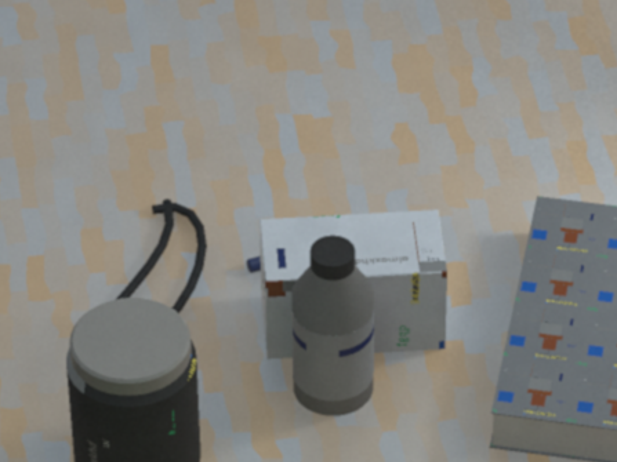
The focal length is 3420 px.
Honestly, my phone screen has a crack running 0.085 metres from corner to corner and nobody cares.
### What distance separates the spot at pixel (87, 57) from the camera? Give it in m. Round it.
approx. 2.6 metres

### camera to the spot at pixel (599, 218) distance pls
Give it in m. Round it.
approx. 2.4 metres

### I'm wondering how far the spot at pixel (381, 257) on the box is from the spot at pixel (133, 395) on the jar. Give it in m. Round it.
approx. 0.2 metres

